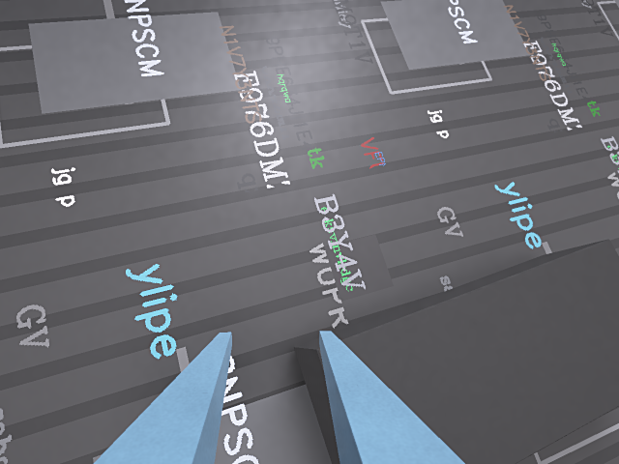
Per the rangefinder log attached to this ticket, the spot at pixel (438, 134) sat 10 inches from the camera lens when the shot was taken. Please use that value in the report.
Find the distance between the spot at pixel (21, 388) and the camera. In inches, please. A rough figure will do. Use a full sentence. Relative to the camera, the spot at pixel (21, 388) sits at a depth of 6 inches.
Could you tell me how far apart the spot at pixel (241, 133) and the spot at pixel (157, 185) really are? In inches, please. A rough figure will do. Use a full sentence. The segment joining the spot at pixel (241, 133) and the spot at pixel (157, 185) has a length of 2 inches.
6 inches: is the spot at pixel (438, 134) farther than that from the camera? yep
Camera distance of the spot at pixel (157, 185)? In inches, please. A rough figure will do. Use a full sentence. The camera is separated from the spot at pixel (157, 185) by 8 inches.
